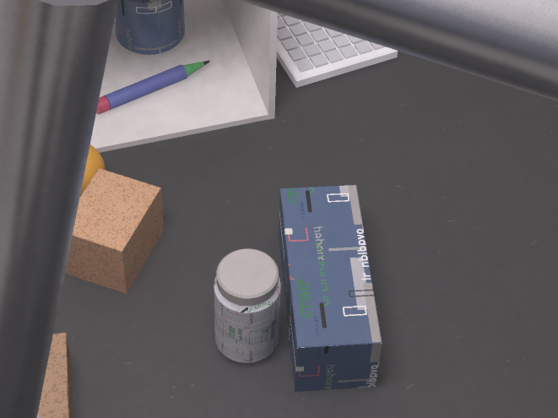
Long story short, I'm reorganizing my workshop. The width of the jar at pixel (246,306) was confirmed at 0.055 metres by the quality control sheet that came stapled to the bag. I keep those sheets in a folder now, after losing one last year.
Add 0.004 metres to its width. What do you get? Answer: 0.059 metres
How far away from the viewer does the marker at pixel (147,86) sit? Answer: 1.343 metres
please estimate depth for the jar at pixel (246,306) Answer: 1.076 metres
